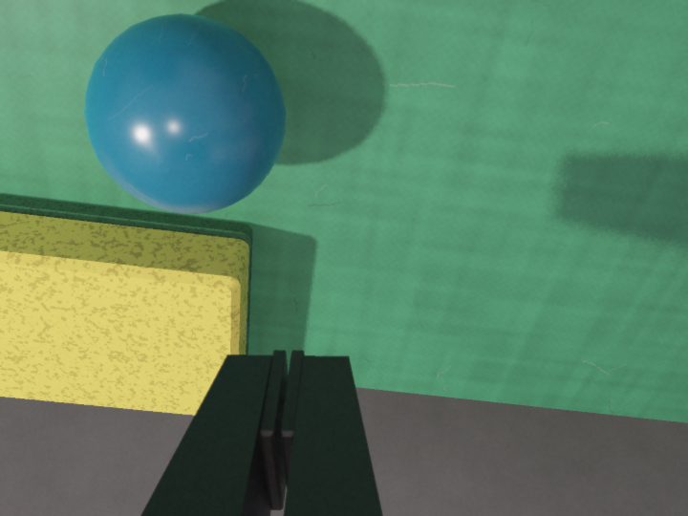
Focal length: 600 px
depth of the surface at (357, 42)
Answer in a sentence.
Relative to the camera, the surface at (357, 42) sits at a depth of 13.4 centimeters.
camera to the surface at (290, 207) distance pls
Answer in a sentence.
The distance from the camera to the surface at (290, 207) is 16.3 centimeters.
The camera is separated from the surface at (290, 207) by 16.3 centimeters.
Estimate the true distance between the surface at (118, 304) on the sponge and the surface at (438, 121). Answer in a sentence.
In the real scene, the surface at (118, 304) on the sponge and the surface at (438, 121) are separated by 9.2 centimeters, point to point.
